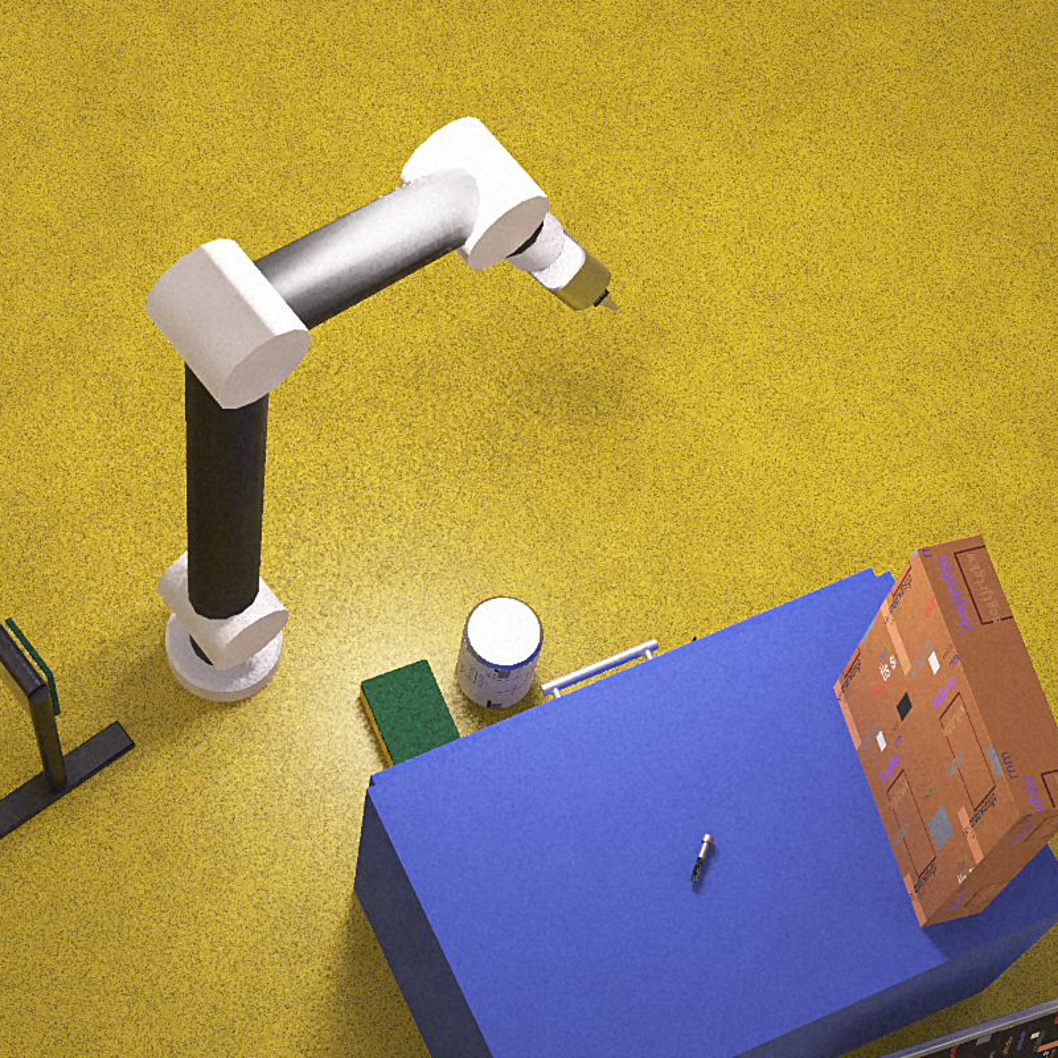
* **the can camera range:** 2.36 m
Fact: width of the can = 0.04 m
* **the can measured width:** 0.04 m
